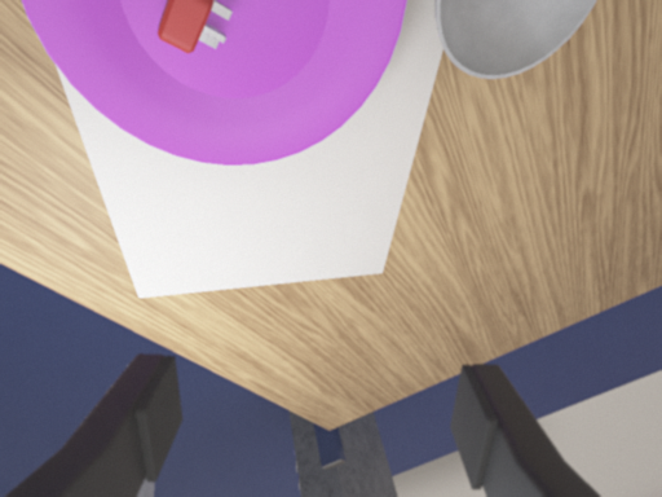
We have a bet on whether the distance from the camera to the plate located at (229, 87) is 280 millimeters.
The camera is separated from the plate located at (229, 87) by 335 millimeters.
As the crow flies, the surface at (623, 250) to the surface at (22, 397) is 2417 millimeters.
